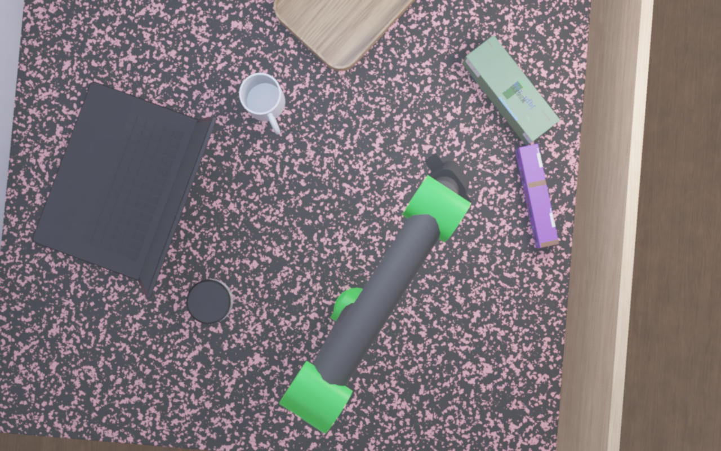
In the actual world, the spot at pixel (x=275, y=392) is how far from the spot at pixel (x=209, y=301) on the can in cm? I'd say 22 cm.
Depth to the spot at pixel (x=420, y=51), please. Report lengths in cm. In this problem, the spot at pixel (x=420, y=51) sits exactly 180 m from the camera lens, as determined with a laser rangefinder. I think there's been a mix-up: it looks like 182 cm, not 180 m.
